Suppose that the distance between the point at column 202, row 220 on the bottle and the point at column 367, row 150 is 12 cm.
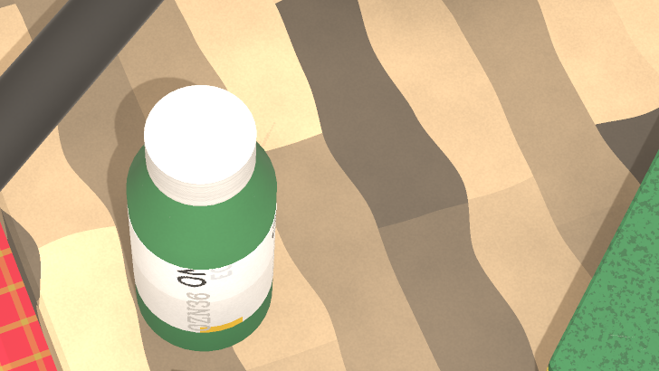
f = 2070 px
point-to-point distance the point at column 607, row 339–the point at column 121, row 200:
16.5 cm
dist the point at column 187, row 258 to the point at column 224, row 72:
12.3 cm
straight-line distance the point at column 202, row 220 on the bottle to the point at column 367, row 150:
12 cm
